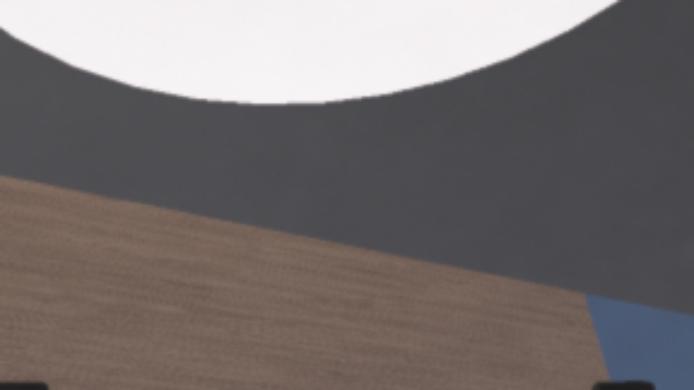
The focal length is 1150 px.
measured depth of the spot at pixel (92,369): 244.1 centimetres
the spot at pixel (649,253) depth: 56.2 centimetres
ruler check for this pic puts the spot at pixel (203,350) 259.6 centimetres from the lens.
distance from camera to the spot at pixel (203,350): 259.6 centimetres
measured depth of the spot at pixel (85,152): 44.4 centimetres
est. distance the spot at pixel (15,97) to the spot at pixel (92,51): 5.6 centimetres
